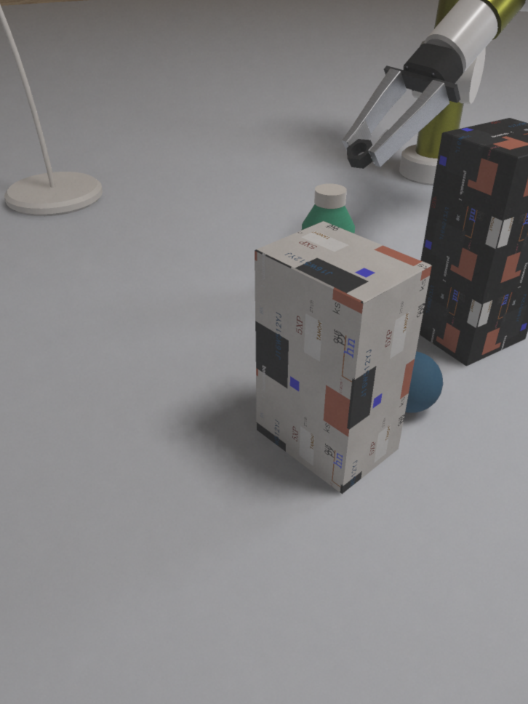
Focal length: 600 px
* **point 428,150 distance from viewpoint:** 900 millimeters.
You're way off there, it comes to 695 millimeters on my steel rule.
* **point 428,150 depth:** 695 millimeters.
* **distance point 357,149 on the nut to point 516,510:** 302 millimeters.
